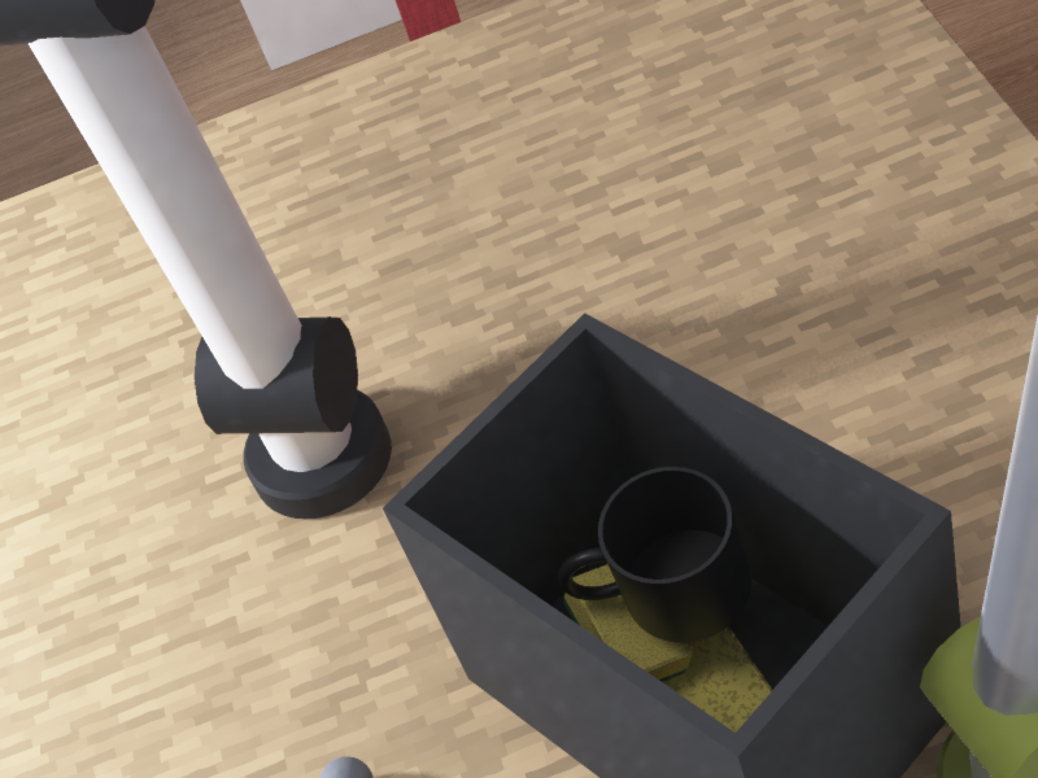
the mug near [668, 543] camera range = 1.22 meters.
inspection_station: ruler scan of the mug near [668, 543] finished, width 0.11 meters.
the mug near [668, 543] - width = 0.11 meters.
